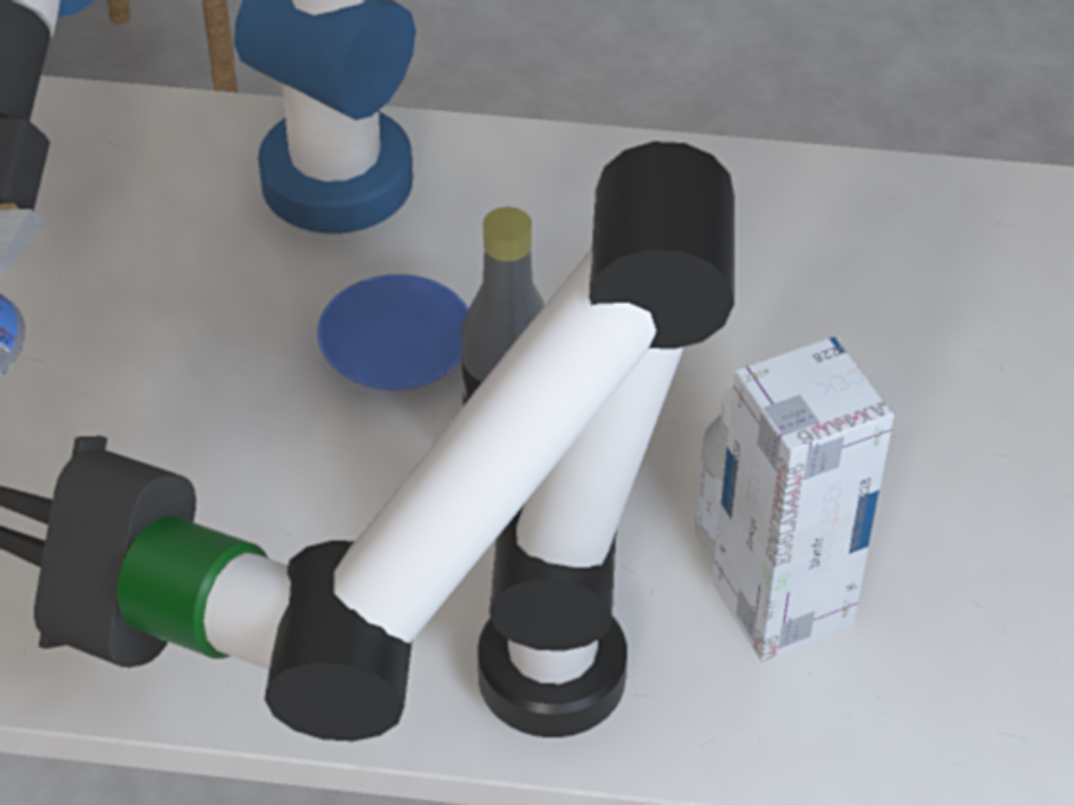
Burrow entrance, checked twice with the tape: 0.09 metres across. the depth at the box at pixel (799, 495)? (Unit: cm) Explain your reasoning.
Real size: about 9.6 cm
Edge pixels: (721, 489), (875, 506)
Size in the image = sqrt((875 - 721)^2 + (506 - 489)^2) = 155 px
Focal length: about 2260 px
Depth = focal length * real size / size in the image = 2260 * 9.6 / 155 = 140.0 cm
